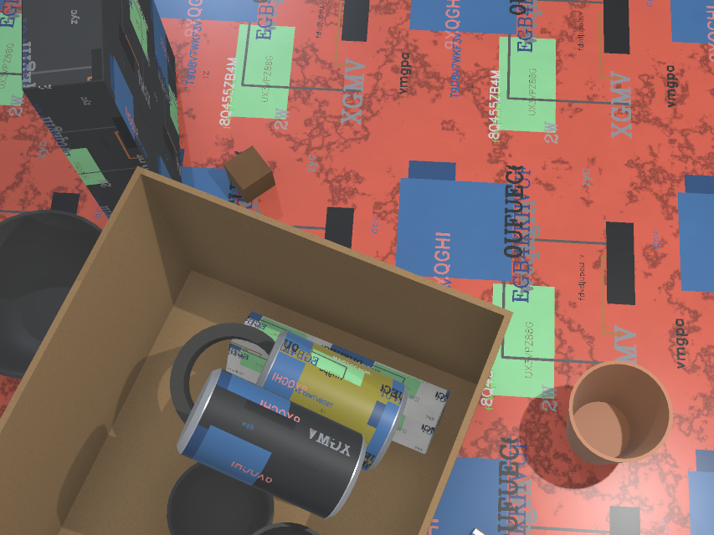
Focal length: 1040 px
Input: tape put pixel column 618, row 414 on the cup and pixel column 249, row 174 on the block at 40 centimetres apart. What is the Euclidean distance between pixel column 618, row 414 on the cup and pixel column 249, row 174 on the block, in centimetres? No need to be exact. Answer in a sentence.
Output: I get 40 centimetres.
